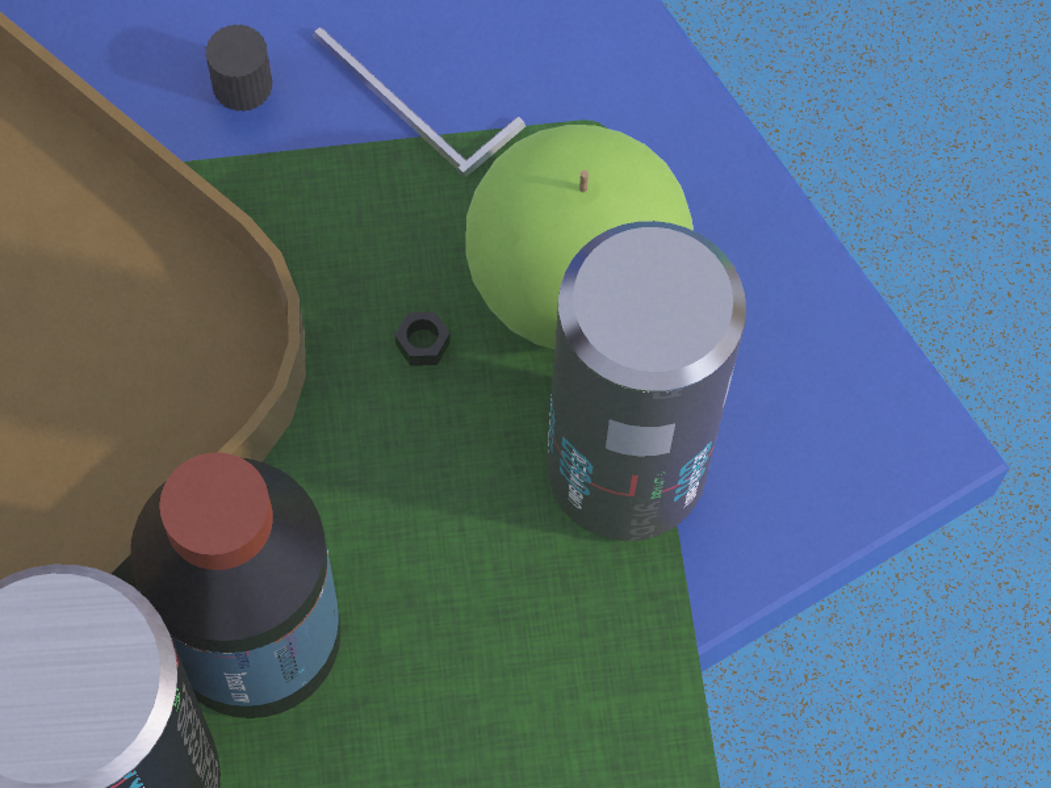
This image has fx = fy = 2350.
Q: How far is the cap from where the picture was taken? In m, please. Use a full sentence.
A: The range from the camera to the cap is 0.812 metres.
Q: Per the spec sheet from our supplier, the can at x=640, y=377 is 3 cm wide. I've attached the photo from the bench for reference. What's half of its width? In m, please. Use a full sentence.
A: That would be 0.015 metres.
